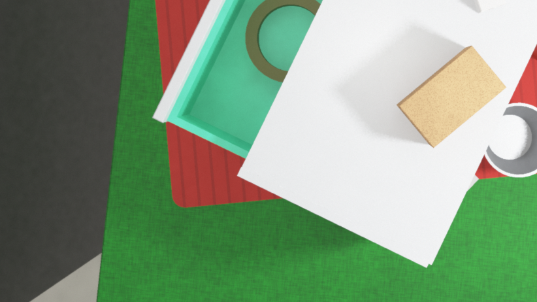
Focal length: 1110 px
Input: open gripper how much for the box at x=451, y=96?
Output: About 5.6cm
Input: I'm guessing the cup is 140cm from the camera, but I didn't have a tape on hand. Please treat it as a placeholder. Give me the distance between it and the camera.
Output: About 142.9cm
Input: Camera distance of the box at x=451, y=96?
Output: About 110.1cm
